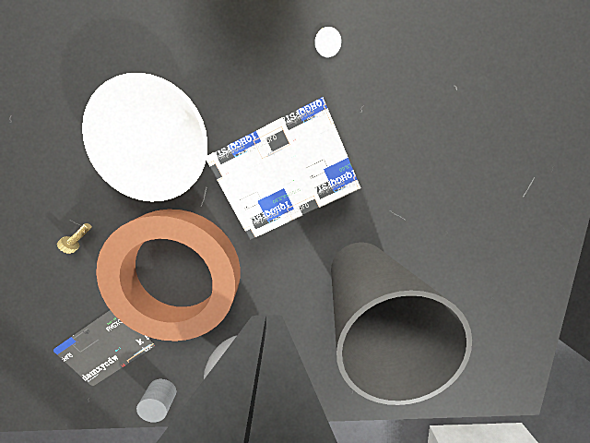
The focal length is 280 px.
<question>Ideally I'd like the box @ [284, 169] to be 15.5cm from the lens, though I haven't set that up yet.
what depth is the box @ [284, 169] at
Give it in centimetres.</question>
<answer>Roughly 20.2cm.</answer>
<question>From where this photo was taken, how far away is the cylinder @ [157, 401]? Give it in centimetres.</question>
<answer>The cylinder @ [157, 401] sits about 26.4cm away.</answer>
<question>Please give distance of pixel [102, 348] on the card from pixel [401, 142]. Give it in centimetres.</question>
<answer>Close to 33.6cm.</answer>
